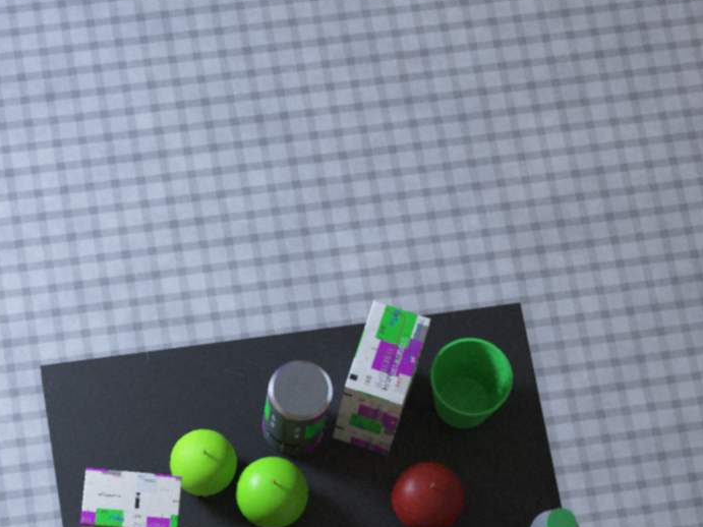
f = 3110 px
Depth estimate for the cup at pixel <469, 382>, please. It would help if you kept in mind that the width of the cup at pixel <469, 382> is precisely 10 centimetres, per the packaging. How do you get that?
Actual size: about 10.0 cm (as stated)
Edge pixels: (438, 410), (499, 349)
Size in the image = sqrt((499 - 438)^2 + (410 - 349)^2) = 86 px
Distance = focal length * actual size / size in the image = 3110 * 10.0 / 86 = 361.6 cm
